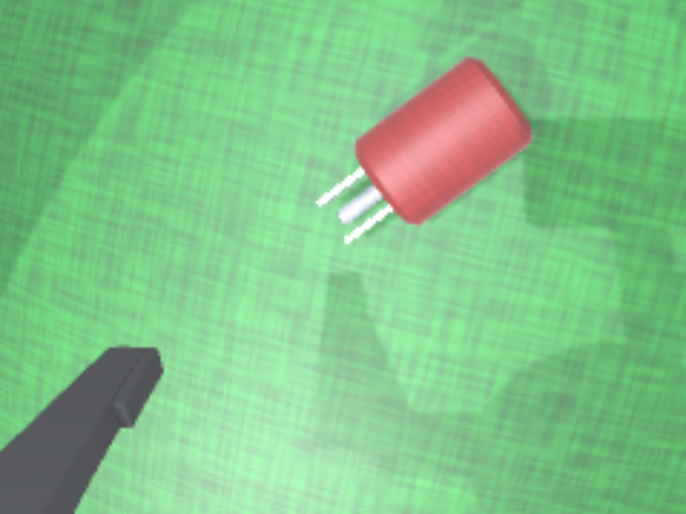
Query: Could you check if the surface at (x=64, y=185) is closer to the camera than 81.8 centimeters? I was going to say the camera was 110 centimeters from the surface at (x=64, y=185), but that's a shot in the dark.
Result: yes
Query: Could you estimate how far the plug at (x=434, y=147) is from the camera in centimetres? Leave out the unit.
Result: 17.2
